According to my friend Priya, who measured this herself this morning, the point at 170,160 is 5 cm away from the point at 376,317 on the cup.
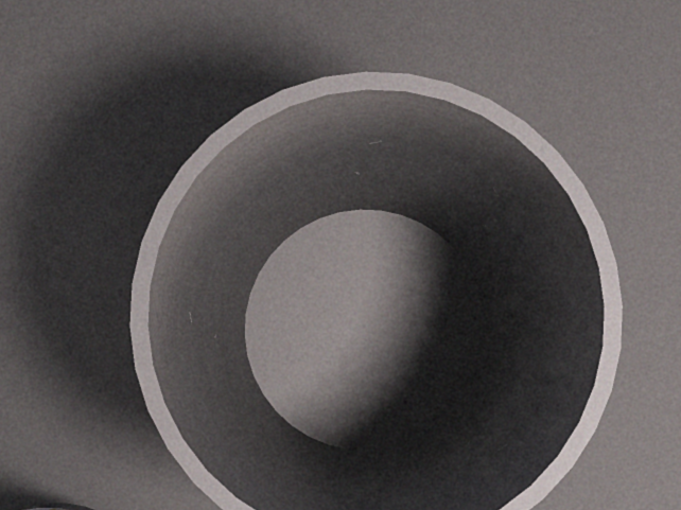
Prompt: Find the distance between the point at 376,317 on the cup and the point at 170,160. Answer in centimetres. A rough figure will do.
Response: 5 cm

